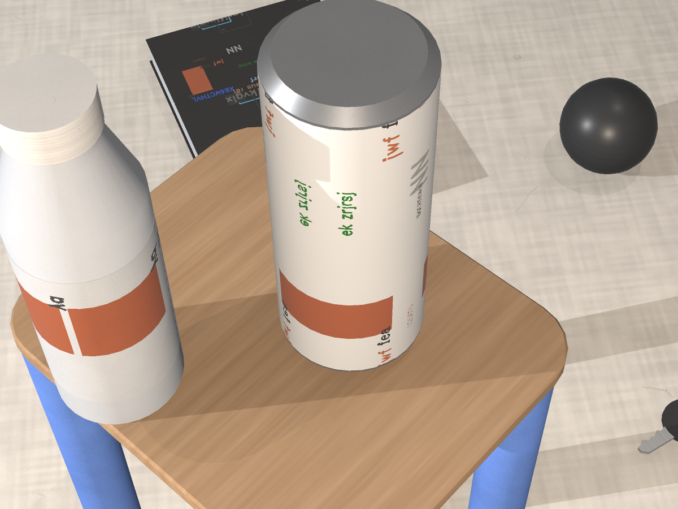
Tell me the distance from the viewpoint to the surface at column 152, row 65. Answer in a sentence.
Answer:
The distance from the camera to the surface at column 152, row 65 is 829 mm.
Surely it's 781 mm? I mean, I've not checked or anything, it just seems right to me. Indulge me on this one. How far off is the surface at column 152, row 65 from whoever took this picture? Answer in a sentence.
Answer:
The surface at column 152, row 65 has a depth from the camera of 829 mm.
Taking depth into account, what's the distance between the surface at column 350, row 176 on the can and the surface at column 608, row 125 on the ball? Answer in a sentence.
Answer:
The straight-line distance between the surface at column 350, row 176 on the can and the surface at column 608, row 125 on the ball is 401 mm.
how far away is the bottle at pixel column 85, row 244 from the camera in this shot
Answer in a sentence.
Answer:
The bottle at pixel column 85, row 244 sits 356 mm from the camera.
